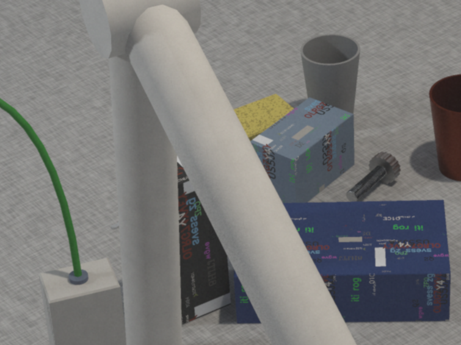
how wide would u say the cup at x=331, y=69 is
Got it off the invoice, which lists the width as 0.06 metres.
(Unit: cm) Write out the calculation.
Actual size ≈ 6.0 cm (given)
No estimate is needed, so the answer is 6.0 cm.
